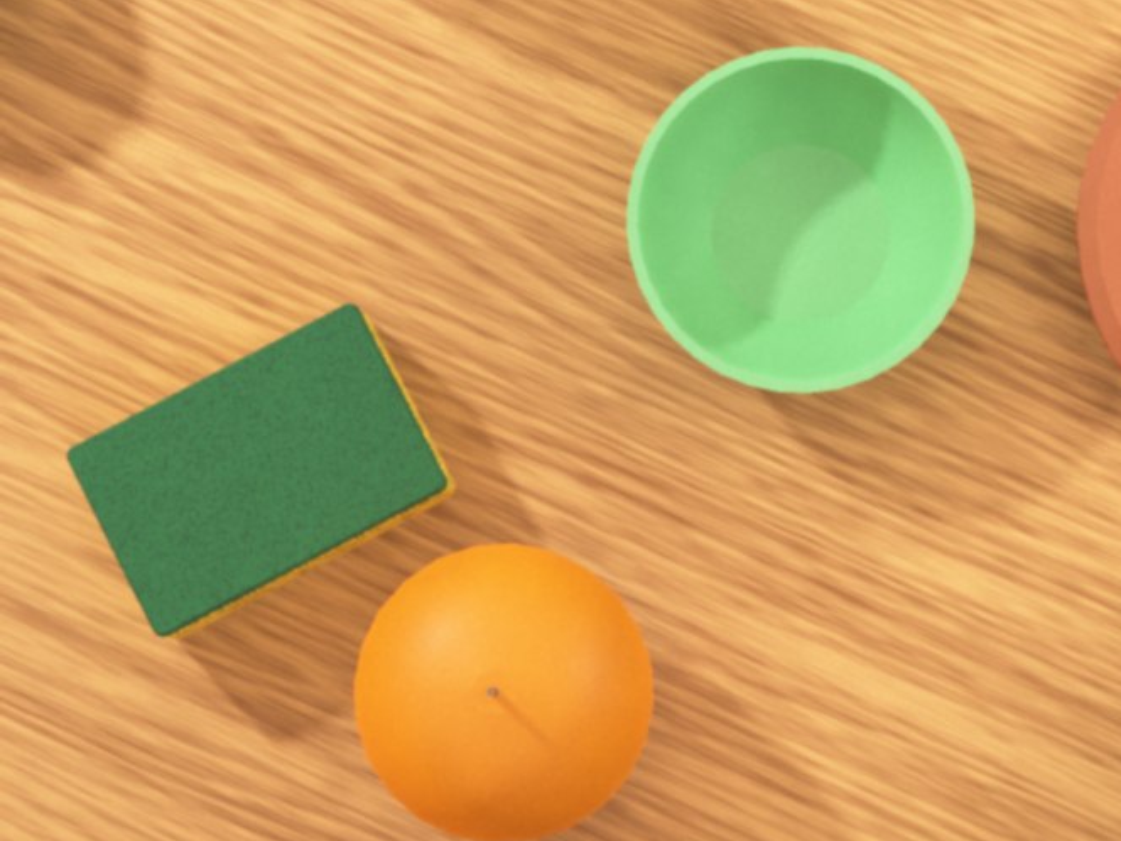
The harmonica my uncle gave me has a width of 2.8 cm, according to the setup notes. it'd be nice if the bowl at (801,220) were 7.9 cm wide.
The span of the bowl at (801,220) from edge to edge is 9.5 cm.
